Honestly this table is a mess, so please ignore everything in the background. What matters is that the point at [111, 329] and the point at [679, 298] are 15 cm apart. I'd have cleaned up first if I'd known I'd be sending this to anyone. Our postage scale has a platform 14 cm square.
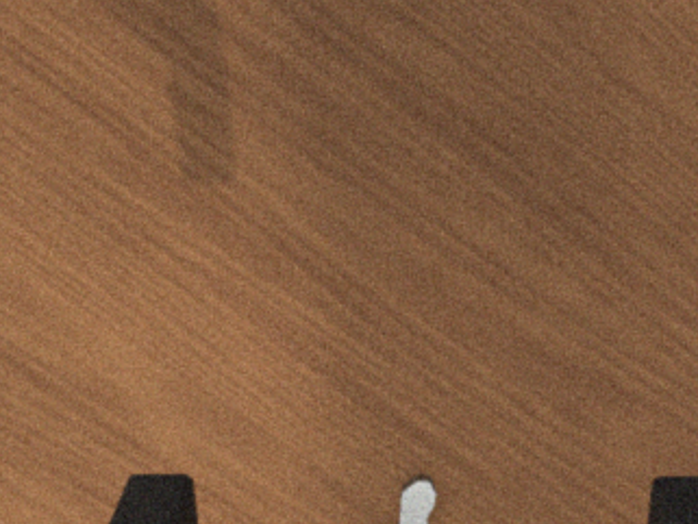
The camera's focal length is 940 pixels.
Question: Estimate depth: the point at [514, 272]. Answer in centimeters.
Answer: 24 cm

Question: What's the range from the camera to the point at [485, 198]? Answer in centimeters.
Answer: 23 cm

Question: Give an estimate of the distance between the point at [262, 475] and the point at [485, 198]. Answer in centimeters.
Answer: 10 cm

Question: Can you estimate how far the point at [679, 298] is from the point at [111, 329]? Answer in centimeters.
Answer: 15 cm

